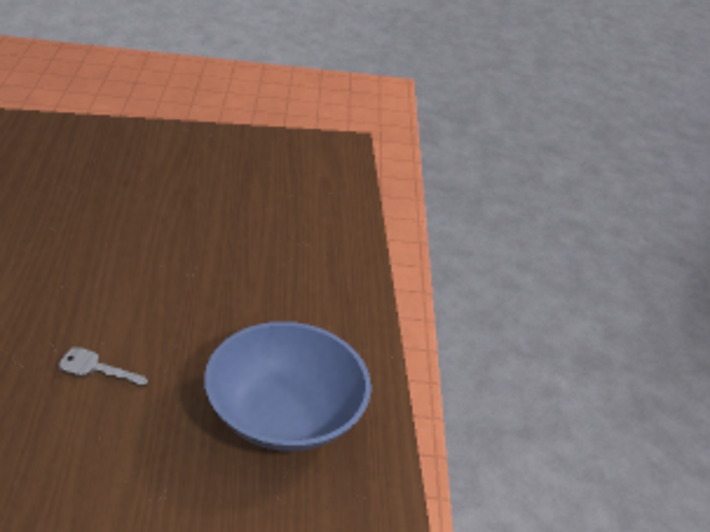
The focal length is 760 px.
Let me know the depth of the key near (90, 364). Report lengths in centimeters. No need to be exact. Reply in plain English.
The key near (90, 364) has a depth from the camera of 42 cm.
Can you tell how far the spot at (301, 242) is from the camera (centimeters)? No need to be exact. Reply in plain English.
The spot at (301, 242) sits 54 cm from the camera.
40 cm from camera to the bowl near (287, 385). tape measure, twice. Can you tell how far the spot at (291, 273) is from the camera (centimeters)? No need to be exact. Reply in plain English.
The range from the camera to the spot at (291, 273) is 48 cm.
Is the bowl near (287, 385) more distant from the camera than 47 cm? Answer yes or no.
no
